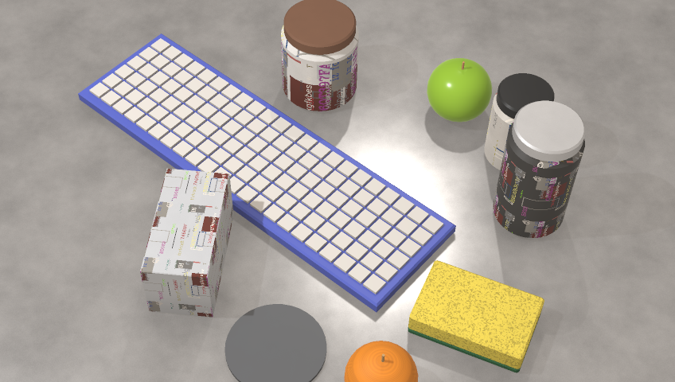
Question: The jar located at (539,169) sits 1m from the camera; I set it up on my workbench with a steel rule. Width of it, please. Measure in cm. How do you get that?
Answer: Distance from the camera = 100.0 cm, as given
Endpoints: (502, 158), (574, 179)
Span in the image = √((574 − 502)² + (179 − 158)²) = 75 px
Focal length ≈ 1080 px
True span = distance from the camera × span in the image / focal length = 100.0 × 75 / 1080 = 6.9 cm
